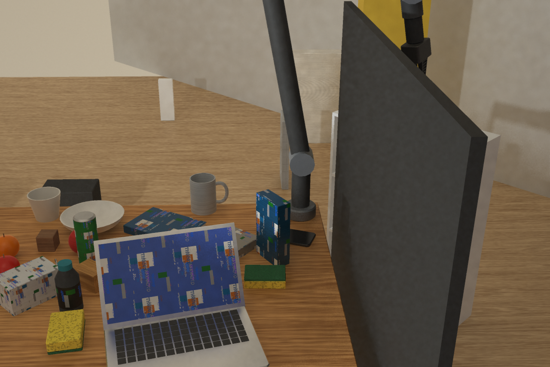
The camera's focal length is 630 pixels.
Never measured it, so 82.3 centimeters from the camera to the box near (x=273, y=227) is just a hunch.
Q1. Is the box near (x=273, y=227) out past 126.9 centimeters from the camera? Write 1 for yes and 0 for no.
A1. 1

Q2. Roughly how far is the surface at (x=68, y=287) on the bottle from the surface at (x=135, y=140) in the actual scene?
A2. 319.8 centimeters

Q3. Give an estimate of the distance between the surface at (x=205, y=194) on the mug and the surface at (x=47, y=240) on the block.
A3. 43.8 centimeters

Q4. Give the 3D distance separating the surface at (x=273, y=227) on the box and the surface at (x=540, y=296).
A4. 173.7 centimeters

